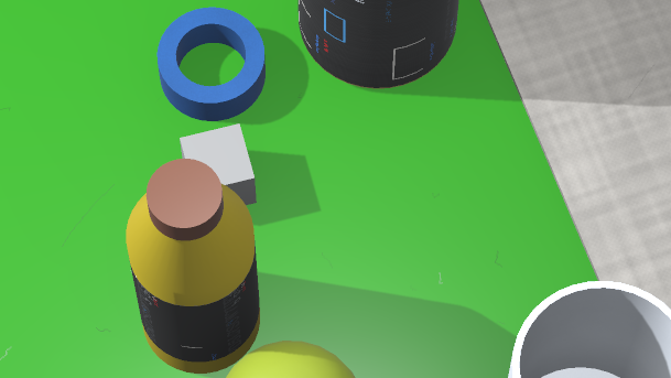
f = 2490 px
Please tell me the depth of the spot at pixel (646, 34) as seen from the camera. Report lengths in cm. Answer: 116.2 cm
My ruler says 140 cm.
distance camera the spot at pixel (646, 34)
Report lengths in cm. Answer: 140 cm
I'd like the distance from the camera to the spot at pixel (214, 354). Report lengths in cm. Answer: 129.7 cm
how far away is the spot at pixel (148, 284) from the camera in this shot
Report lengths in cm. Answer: 122.5 cm
